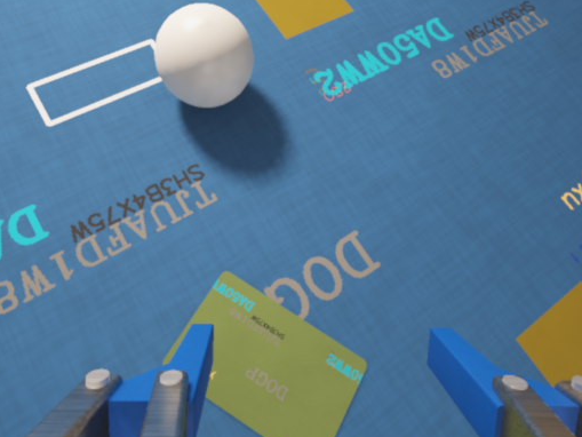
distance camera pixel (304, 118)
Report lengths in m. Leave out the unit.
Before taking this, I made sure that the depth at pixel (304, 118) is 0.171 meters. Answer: 0.171
